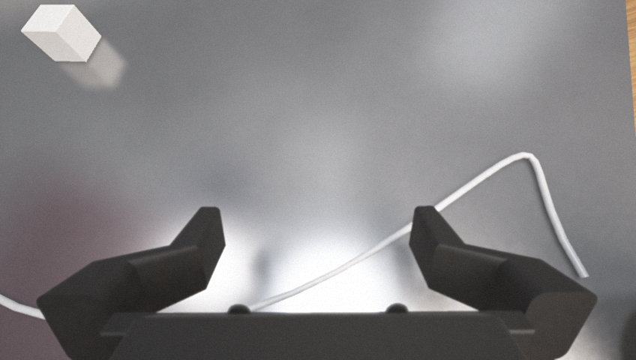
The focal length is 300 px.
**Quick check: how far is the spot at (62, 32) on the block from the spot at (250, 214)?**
174 millimeters

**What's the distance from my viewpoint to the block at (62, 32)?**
186 millimeters

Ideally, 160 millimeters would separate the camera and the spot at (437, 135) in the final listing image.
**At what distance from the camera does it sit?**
155 millimeters

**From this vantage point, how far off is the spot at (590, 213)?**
131 millimeters

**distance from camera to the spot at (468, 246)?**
87 millimeters

